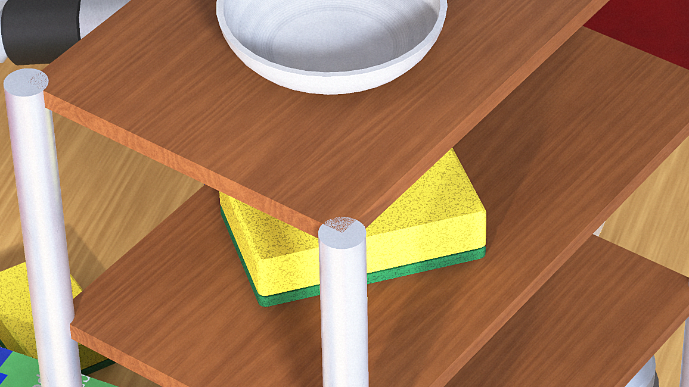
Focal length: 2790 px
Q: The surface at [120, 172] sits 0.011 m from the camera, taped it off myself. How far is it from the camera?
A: It looks closer to 2.03 m, so I'd double-check that 0.011 m.
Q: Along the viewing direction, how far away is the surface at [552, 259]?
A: 1.32 m
